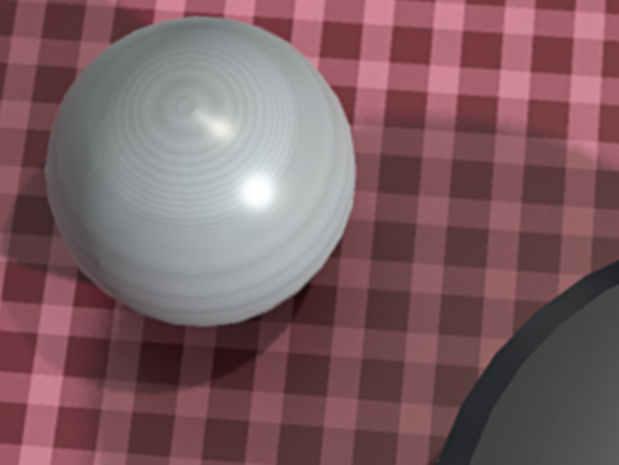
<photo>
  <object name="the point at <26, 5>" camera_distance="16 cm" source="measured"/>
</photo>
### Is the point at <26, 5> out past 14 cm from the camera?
Yes.

